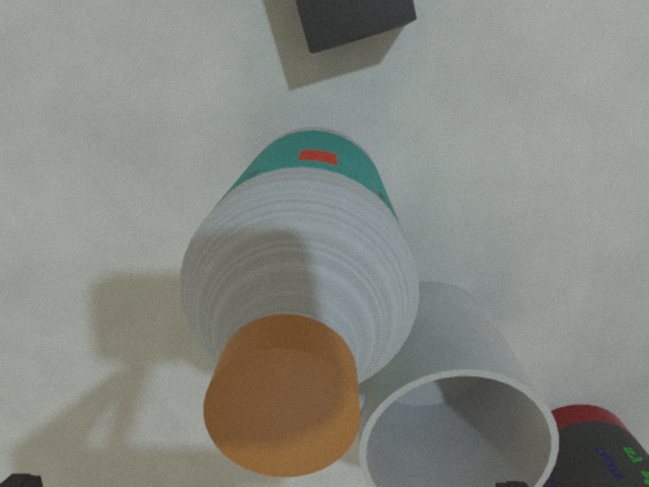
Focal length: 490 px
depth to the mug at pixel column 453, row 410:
0.279 meters
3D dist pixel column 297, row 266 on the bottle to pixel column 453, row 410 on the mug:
0.206 meters
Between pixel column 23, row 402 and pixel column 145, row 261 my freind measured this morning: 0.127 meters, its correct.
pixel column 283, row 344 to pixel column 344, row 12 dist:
0.148 meters
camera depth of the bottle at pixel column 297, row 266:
0.112 meters
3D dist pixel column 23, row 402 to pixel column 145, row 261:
0.127 meters
